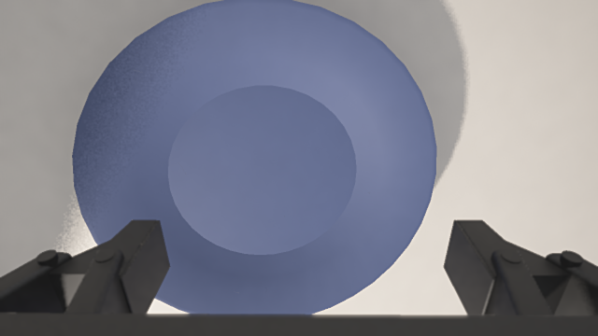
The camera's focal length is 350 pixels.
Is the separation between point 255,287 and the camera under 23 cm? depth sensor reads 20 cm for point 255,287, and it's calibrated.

yes

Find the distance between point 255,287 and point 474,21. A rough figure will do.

about 18 cm

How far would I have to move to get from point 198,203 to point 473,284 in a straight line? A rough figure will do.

about 14 cm

